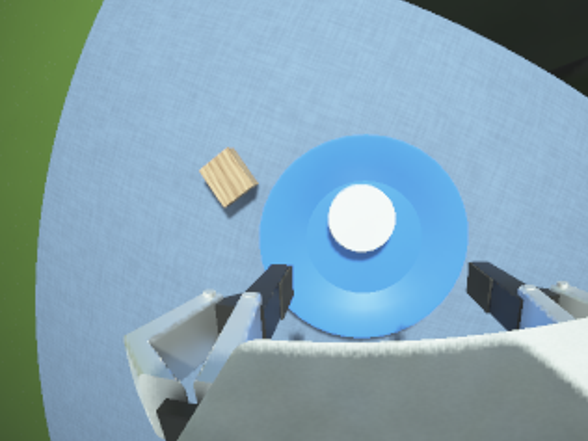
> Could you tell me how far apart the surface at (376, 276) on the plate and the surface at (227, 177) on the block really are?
16.5 cm
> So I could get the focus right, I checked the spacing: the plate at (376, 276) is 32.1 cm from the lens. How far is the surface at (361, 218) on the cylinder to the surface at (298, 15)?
20 cm
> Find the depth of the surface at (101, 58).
32.4 cm
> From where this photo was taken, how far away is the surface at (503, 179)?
29.1 cm
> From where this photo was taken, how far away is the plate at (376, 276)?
32.1 cm
